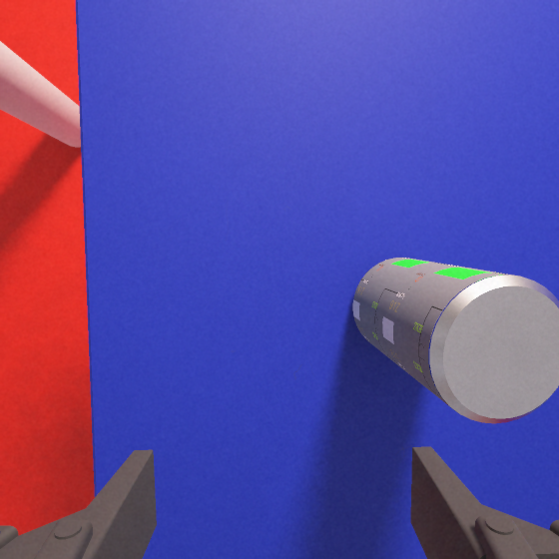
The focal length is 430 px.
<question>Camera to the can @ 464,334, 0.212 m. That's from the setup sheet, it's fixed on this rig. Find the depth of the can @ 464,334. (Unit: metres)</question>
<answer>0.212 m</answer>
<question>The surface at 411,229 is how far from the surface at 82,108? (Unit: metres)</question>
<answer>0.267 m</answer>
